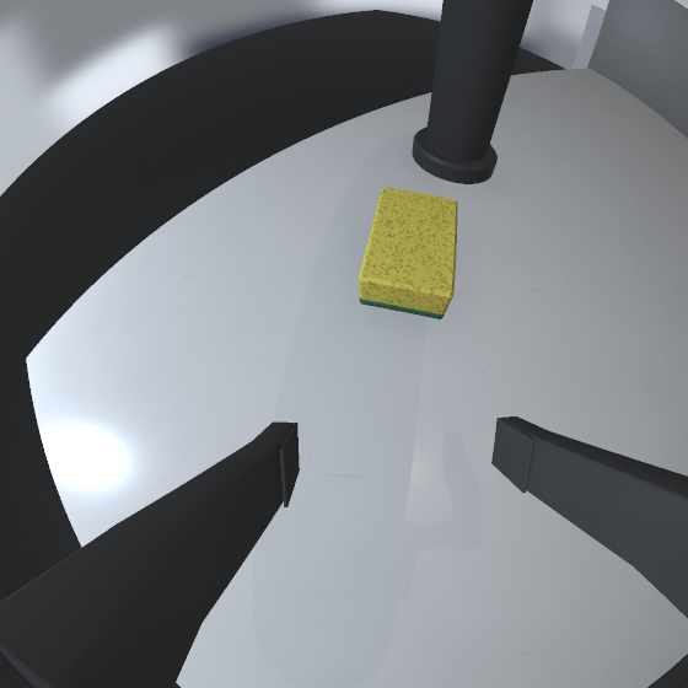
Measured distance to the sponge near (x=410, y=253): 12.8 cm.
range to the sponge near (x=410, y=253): 12.8 cm
